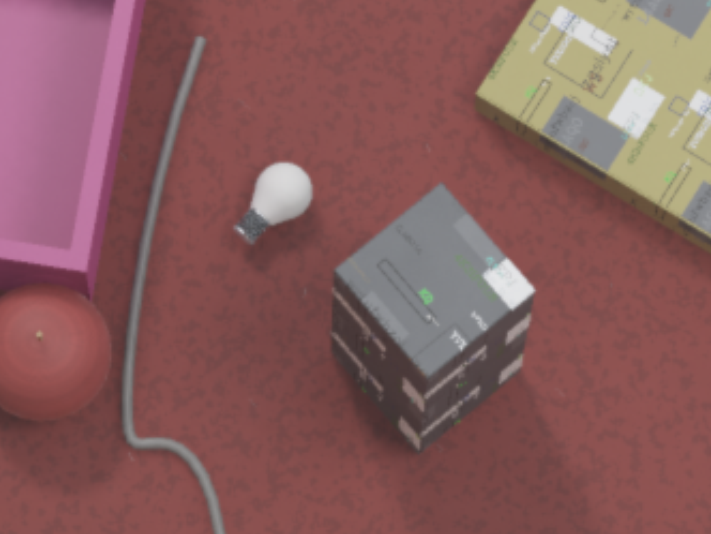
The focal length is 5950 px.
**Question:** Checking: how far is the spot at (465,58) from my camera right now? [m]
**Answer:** Around 3.03 meters

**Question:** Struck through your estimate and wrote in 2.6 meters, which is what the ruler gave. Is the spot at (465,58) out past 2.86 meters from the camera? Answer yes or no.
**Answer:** No

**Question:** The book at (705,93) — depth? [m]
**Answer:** Around 2.57 meters

